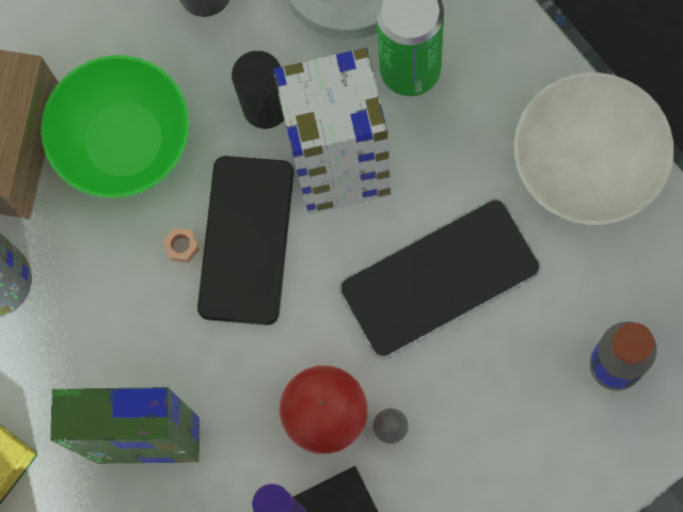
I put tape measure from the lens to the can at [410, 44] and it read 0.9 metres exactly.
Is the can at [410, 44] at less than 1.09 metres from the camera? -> Yes.
